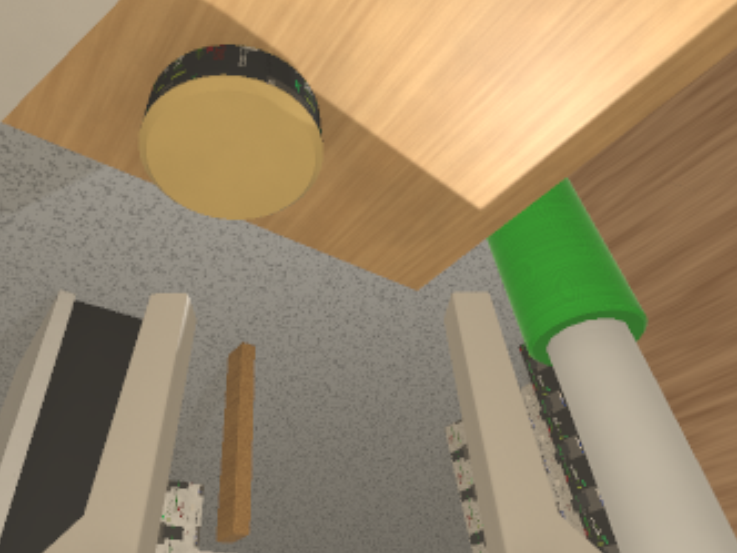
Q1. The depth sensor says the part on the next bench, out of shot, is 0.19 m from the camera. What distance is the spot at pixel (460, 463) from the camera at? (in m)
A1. roughly 2.657 m

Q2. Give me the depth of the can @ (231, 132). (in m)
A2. roughly 0.223 m

